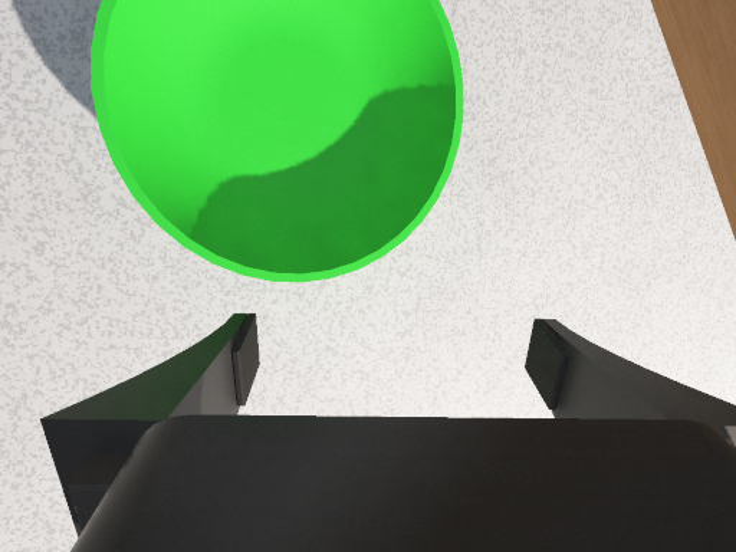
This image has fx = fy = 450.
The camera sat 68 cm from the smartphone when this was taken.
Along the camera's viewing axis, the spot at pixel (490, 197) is 19 cm out.
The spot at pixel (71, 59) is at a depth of 14 cm.
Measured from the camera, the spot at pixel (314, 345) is 19 cm away.
